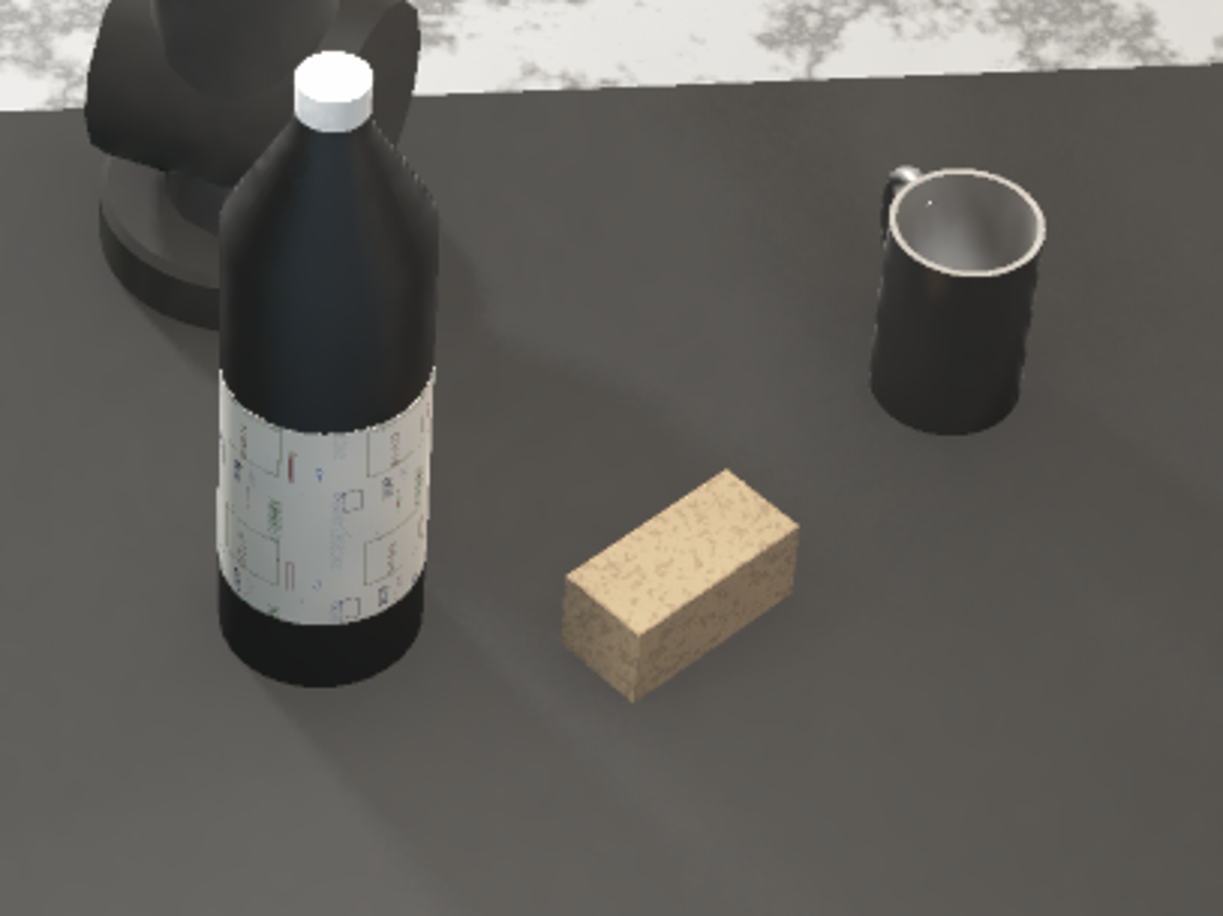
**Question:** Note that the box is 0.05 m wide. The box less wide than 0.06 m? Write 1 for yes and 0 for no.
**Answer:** 1

